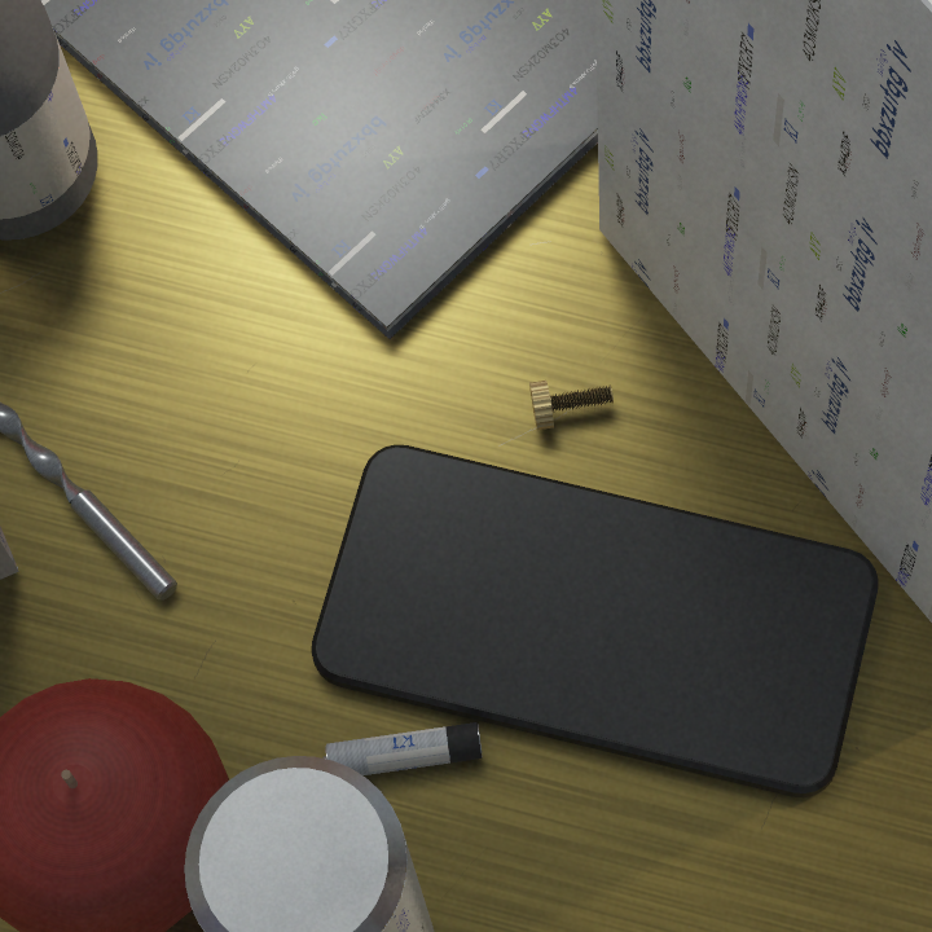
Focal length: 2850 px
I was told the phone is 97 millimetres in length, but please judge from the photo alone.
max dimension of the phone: 156 millimetres
